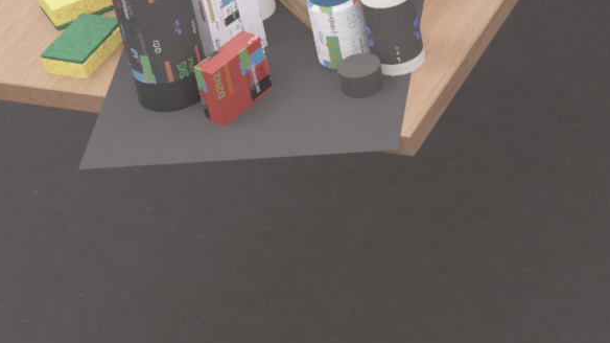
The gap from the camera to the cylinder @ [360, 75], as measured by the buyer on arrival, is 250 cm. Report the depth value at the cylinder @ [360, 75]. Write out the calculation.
Distance from the camera = 250.0 cm, as given
Answer: 250.0 cm
